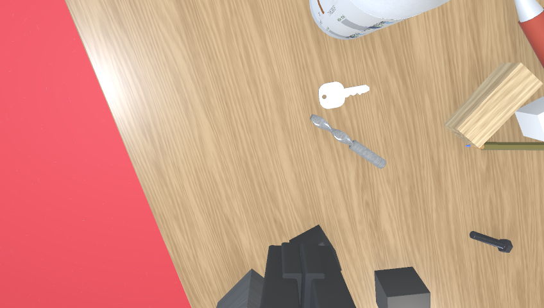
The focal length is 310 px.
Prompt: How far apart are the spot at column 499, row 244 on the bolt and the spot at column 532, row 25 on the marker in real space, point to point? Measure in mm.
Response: 205

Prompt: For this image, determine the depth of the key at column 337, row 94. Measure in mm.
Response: 283

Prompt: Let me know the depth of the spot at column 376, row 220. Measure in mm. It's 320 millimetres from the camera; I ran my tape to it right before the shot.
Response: 320

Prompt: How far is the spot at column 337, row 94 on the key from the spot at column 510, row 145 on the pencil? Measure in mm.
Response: 169

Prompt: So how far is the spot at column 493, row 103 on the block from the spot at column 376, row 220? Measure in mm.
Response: 148

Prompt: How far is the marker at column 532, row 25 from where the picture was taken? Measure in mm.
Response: 255

